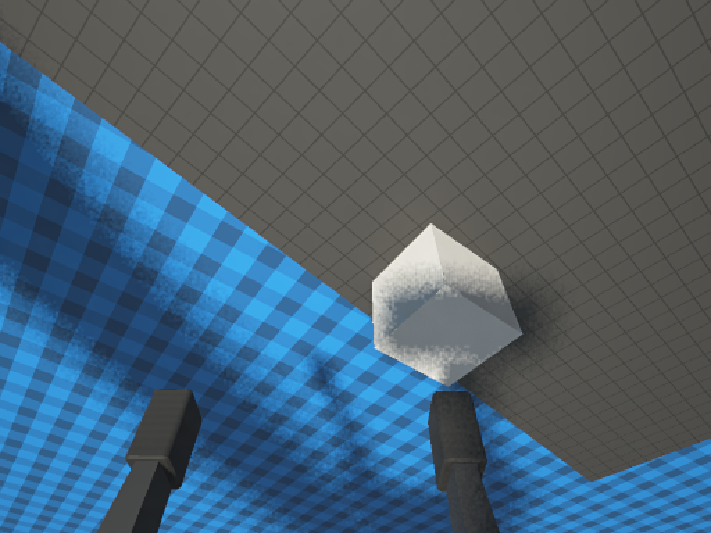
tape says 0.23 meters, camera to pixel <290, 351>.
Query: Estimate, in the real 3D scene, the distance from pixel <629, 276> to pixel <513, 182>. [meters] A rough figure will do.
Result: ~0.08 meters.
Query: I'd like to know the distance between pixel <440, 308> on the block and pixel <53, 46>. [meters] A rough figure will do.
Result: ~0.15 meters.
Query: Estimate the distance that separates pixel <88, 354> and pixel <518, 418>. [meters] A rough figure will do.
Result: ~0.24 meters.
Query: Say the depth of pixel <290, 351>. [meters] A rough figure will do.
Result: 0.23 meters.
